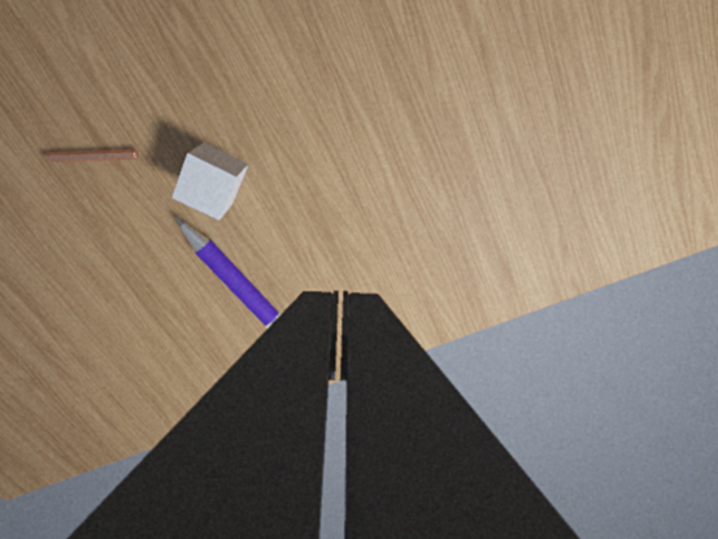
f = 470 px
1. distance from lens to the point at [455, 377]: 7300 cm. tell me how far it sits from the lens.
7300 cm can't be right. It looks like about 135.4 cm.
